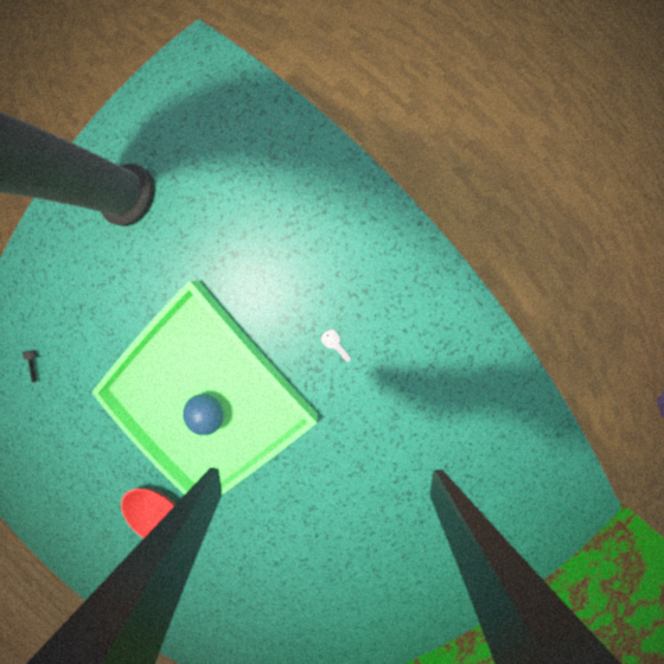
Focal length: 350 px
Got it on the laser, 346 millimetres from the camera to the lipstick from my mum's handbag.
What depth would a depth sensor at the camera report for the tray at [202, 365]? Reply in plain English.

That's 444 millimetres.

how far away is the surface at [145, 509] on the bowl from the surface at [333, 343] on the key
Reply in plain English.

Close to 437 millimetres.

